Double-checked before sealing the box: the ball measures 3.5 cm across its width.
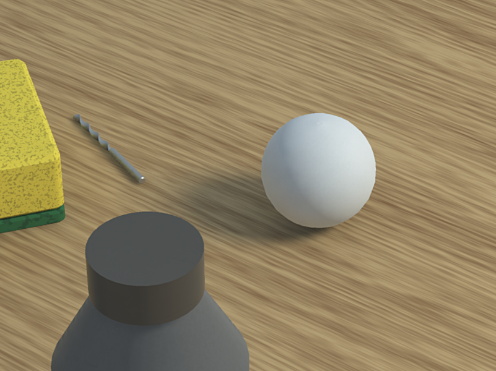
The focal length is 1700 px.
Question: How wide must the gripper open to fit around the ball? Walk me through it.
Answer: Real span ≈ 3.5 cm (from the question)
Answer: 3.5 cm
